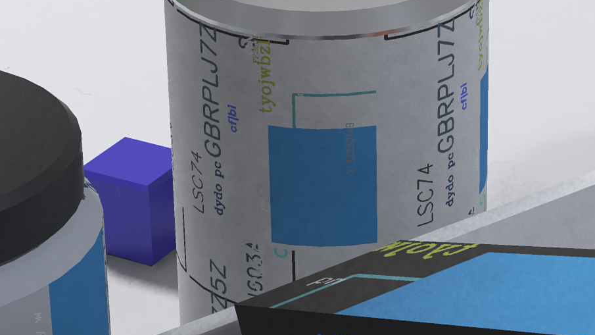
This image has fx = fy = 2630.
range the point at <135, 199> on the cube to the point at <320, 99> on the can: 13 cm.
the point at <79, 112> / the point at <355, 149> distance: 22 cm.
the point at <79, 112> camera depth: 78 cm.
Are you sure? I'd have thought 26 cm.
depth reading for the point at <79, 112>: 78 cm.
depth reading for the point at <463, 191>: 60 cm.
